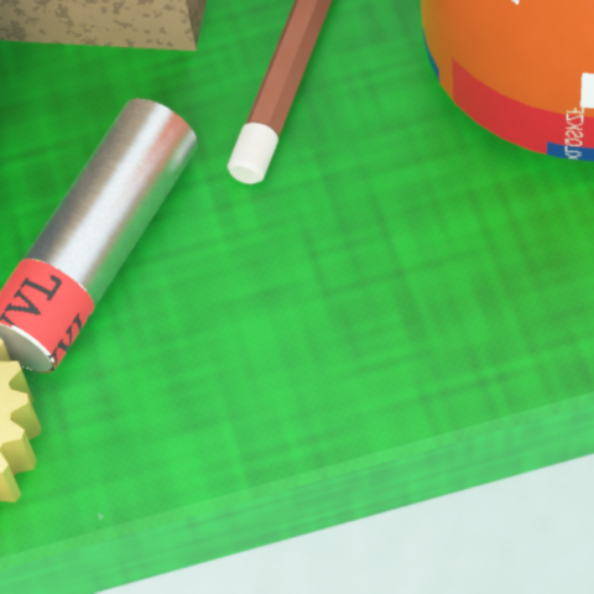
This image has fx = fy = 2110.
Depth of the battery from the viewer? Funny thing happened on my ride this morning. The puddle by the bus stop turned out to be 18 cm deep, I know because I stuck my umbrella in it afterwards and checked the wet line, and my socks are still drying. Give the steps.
Physical span ≈ 7.2 cm
Endpoints: (10, 356), (173, 111)
Span in the image = √((173 - 10)² + (356 - 111)²) = 294 px
Distance = focal length · physical span / span in the image = 2110 · 7.2 / 294 = 51.7 cm
